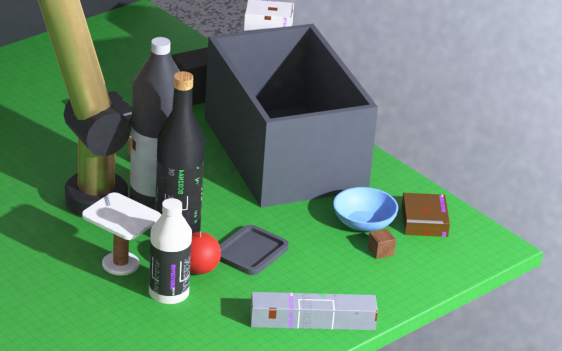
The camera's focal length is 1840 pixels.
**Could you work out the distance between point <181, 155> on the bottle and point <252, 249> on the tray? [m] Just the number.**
0.21

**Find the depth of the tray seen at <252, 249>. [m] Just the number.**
3.01

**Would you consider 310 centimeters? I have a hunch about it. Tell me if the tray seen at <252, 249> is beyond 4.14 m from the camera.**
no

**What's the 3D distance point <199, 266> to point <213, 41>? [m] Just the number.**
0.5

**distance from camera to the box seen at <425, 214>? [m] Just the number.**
3.09

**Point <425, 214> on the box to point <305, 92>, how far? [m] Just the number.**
0.42

